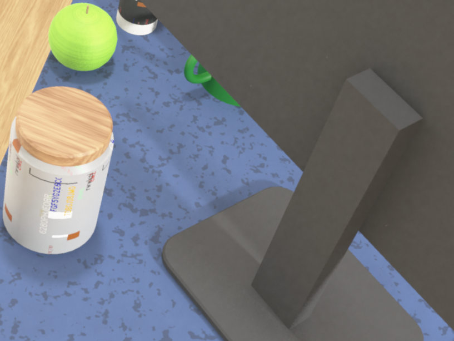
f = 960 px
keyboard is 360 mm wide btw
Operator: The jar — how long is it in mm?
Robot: 154
